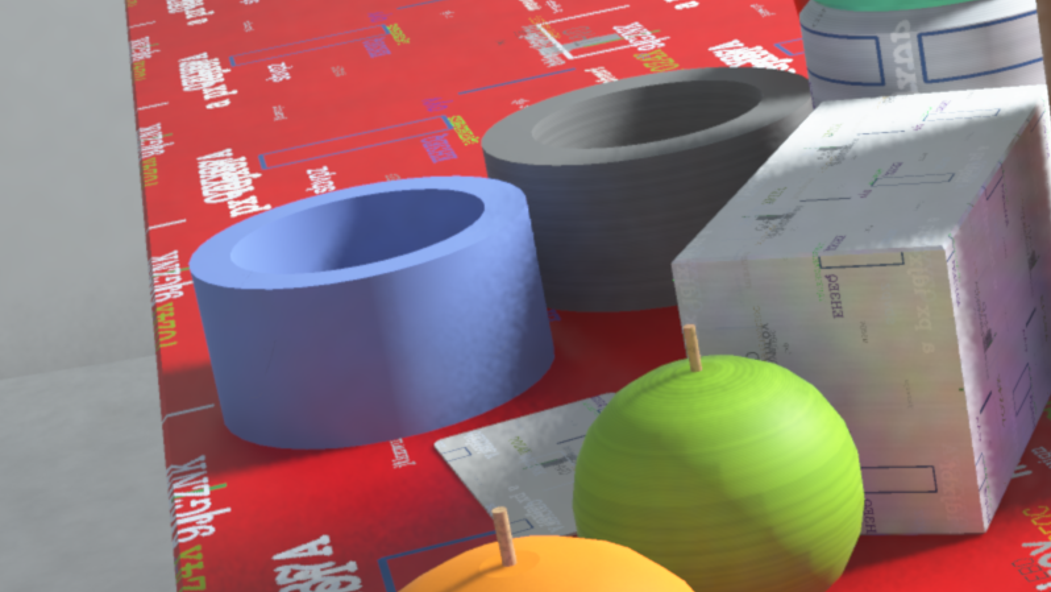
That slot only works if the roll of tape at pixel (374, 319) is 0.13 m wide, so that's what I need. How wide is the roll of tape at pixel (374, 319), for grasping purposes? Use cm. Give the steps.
Distance ~ 72.1 cm
Endpoints: (208, 346), (540, 280)
Size in the image = sqrt((540 - 208)**2 + (346 - 280)**2) = 338 px
Focal length ~ 2500 px
Real size = distance * size in the image / focal length = 72.1 * 338 / 2500 = 9.7 cm
